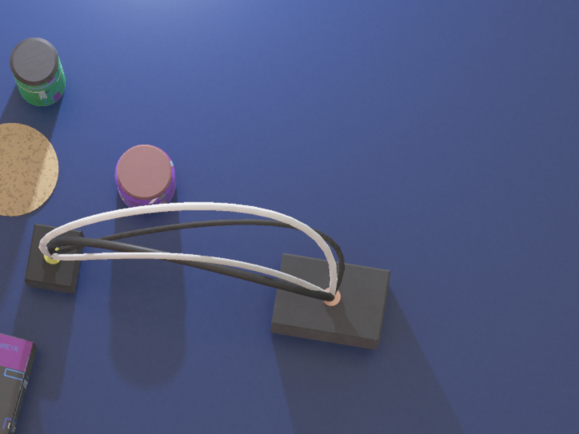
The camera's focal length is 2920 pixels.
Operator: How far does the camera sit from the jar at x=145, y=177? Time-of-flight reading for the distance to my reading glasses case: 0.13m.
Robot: Approximately 3.15m.
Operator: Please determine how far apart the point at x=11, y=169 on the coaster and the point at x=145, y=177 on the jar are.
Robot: Approximately 0.18m.
